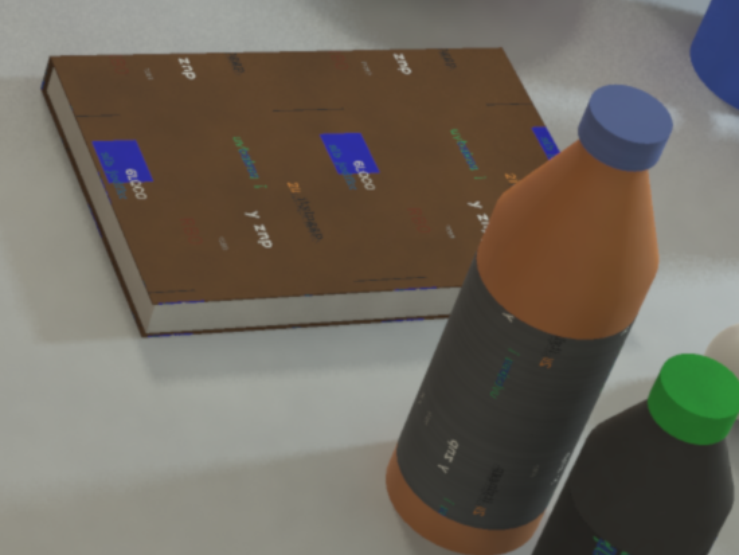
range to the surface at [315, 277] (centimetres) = 121.5
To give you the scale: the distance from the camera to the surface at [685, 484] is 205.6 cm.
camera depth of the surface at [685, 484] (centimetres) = 205.6
